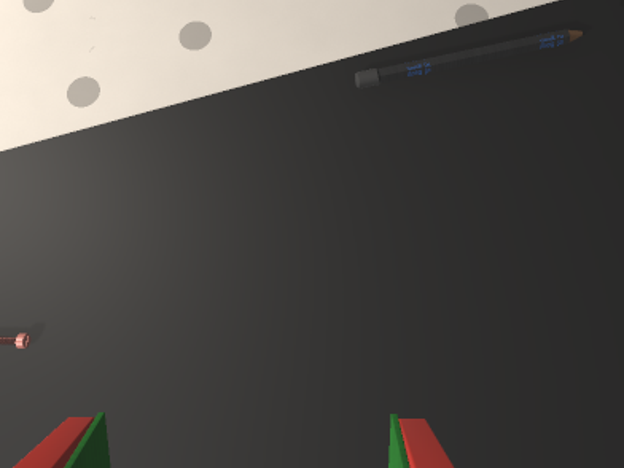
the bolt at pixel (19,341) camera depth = 21.4 centimeters
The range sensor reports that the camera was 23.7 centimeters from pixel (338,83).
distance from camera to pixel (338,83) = 23.7 centimeters
